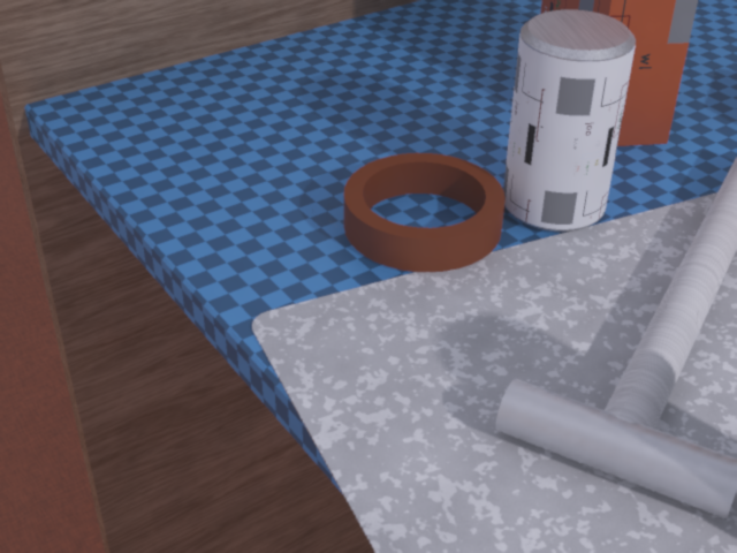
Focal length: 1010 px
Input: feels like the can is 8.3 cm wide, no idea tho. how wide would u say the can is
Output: 6.4 cm
